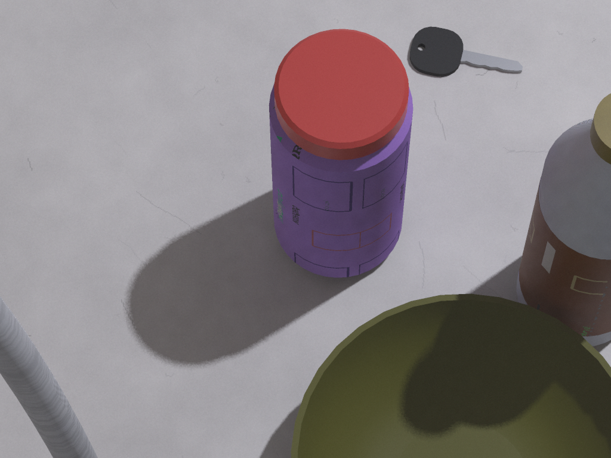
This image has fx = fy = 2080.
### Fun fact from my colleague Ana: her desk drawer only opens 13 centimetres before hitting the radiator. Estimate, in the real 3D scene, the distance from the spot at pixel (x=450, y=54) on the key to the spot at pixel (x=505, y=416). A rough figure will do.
20 centimetres.

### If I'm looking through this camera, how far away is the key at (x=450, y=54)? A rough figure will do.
106 centimetres.

